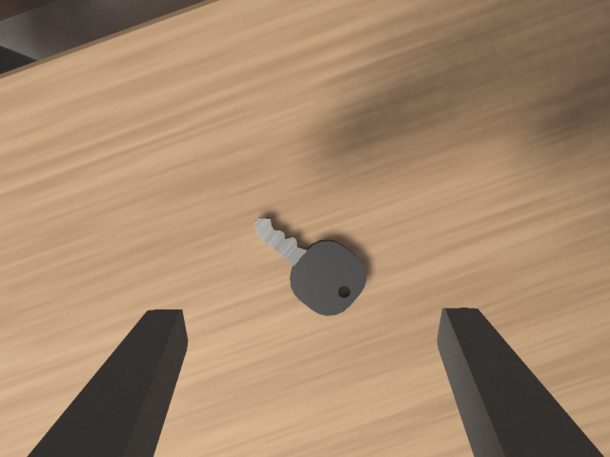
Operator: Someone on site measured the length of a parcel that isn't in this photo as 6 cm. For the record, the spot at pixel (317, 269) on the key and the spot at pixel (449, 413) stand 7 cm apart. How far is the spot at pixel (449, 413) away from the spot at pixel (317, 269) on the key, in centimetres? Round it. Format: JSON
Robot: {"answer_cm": 7}
